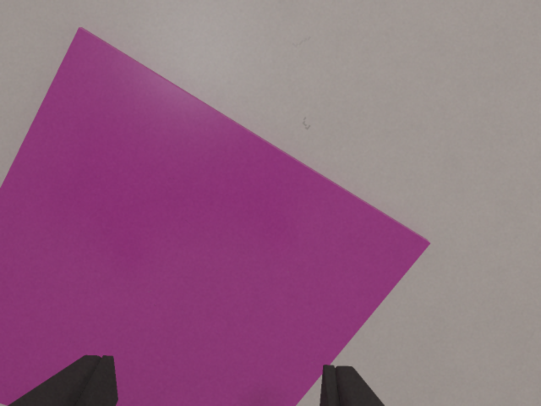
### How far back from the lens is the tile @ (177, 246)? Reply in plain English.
105 millimetres from the camera.

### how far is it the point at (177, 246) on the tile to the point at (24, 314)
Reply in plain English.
roughly 40 millimetres

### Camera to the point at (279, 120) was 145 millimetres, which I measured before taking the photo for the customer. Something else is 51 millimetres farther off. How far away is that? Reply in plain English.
That comes to 196 millimetres.

